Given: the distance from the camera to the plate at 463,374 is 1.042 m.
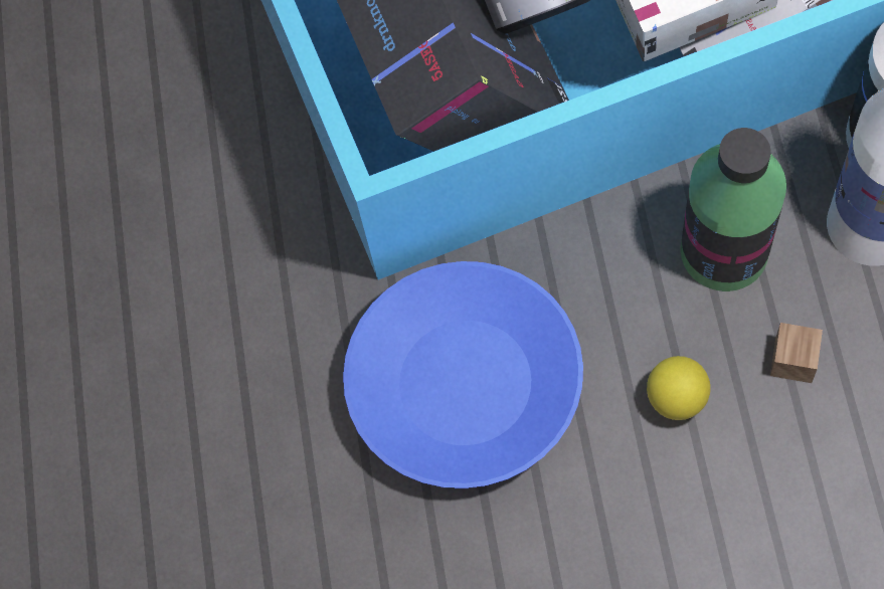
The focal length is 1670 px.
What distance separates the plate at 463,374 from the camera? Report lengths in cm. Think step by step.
Depth = 104.2 cm (from the question)
There's nothing to calculate: the depth is 104.2 cm.
